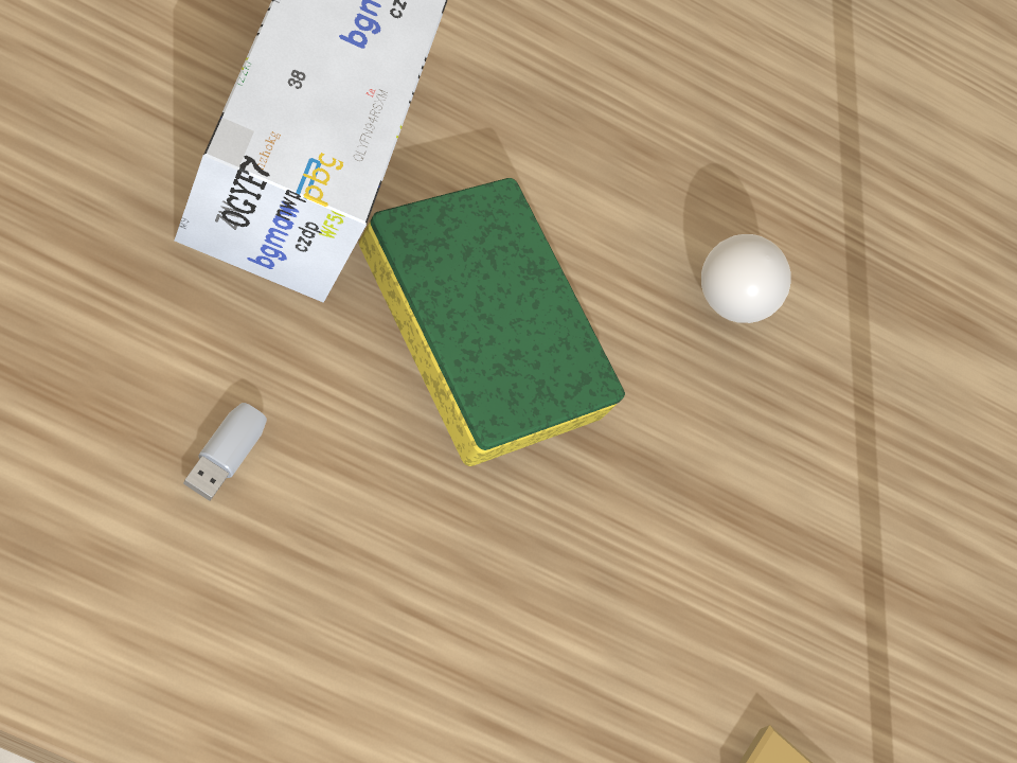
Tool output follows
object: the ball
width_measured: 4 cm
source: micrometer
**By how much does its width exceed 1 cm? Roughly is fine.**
3 cm

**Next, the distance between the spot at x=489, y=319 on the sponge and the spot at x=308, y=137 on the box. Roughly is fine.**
around 11 cm

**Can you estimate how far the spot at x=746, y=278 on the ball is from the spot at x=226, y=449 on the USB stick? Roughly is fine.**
around 25 cm

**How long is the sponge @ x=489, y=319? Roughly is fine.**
around 11 cm

